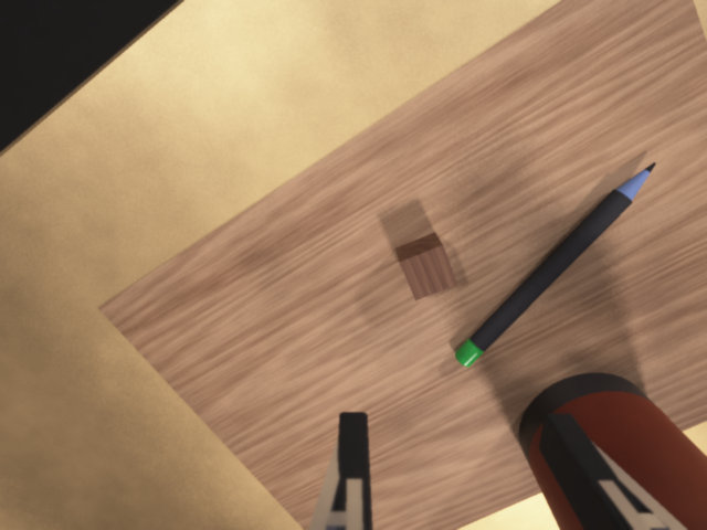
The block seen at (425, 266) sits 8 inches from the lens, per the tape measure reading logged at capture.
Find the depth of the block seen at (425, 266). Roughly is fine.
It's 8 inches away.
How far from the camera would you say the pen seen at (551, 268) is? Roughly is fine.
That's 8 inches.
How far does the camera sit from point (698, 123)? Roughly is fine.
That's 8 inches.
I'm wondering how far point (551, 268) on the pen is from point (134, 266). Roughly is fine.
I get 8 inches.
